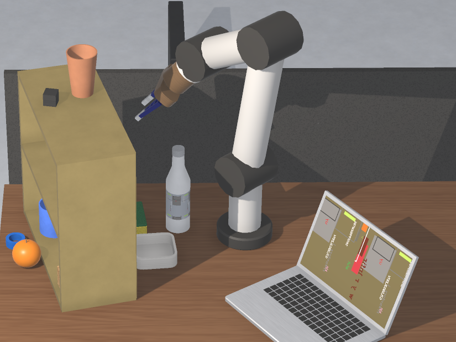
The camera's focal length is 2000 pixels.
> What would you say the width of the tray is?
roughly 0.3ft
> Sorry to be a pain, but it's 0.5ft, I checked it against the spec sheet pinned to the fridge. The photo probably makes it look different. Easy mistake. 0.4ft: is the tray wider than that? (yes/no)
yes
